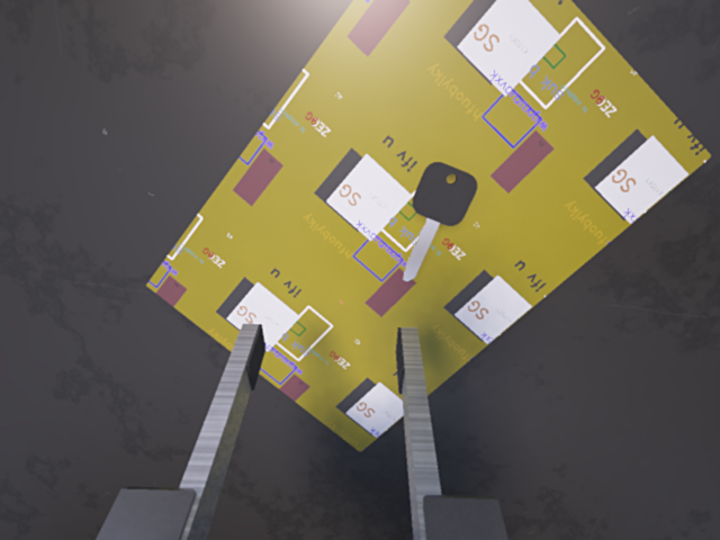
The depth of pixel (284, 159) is 16.6 centimetres.
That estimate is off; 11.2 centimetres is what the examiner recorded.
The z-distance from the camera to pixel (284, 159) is 11.2 centimetres.
